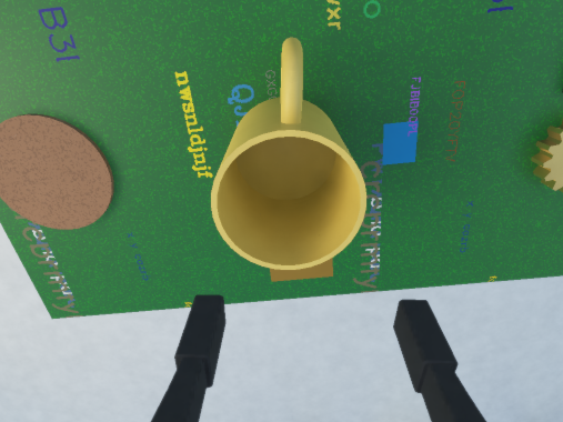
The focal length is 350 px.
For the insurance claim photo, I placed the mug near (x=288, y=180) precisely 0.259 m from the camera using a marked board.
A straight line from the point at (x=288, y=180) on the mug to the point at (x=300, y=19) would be 0.104 m long.
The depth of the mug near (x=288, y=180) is 0.259 m.
